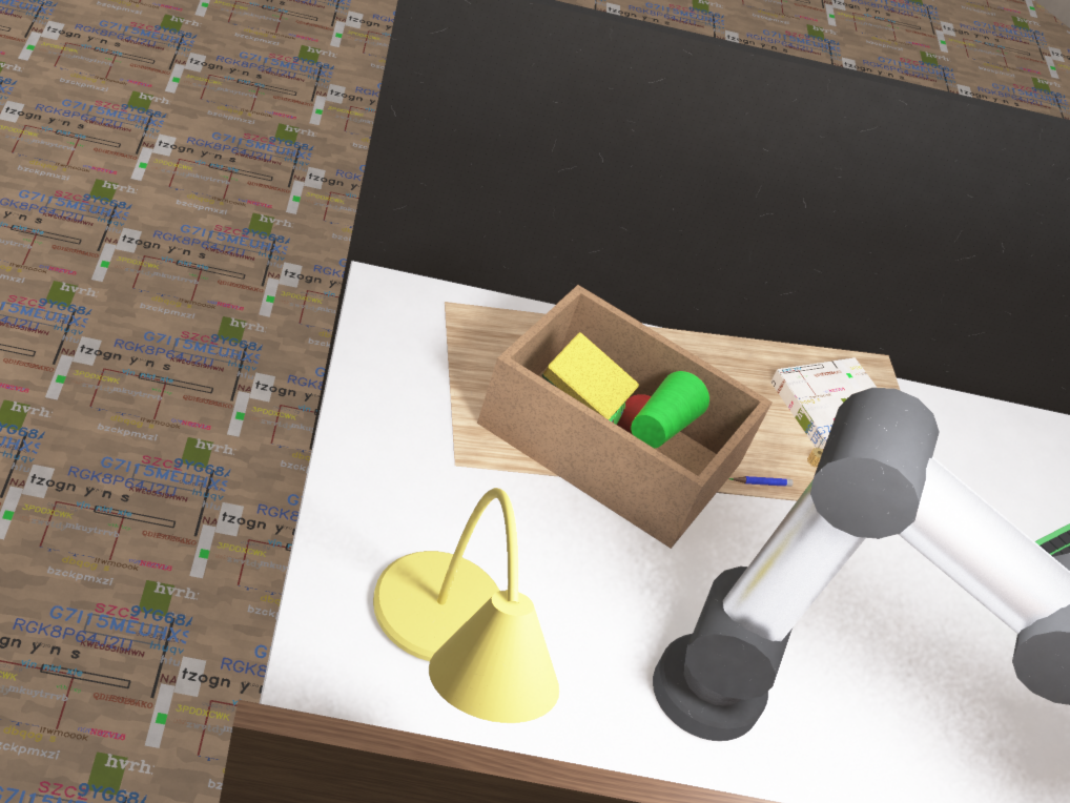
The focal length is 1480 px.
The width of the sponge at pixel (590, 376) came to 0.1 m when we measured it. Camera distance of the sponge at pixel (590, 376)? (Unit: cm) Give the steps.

Real size = 10.0 cm, as given
Endpoints: (560, 353), (619, 406)
Apparent size = √((619 - 560)² + (406 - 353)²) = 79 px
Distance = focal length × real size / apparent size = 1480 × 10.0 / 79 = 187.3 cm
